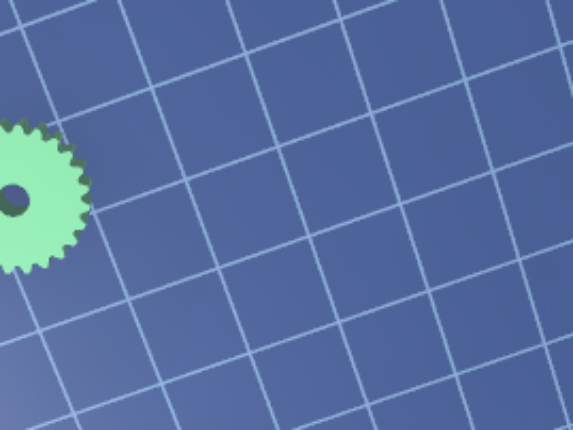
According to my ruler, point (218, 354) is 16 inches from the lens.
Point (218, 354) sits 16 inches from the camera.
